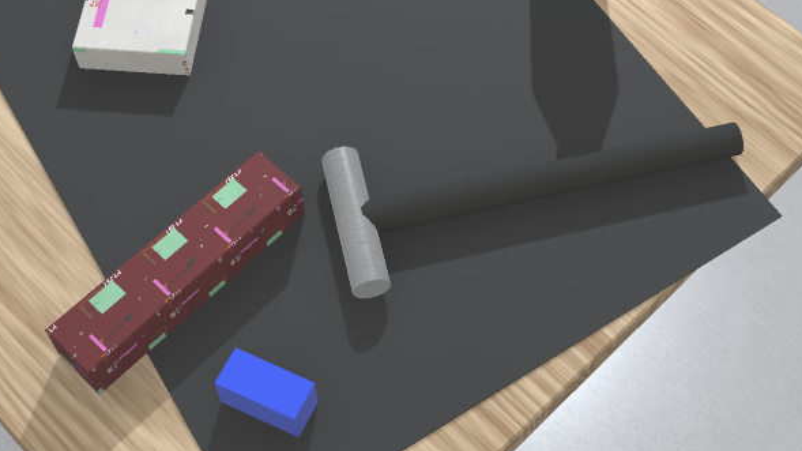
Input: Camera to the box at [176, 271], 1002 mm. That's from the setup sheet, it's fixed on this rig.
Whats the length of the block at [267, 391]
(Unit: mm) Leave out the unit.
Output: 70
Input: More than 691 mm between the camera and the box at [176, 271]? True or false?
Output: true
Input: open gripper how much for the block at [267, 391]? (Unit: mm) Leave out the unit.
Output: 39
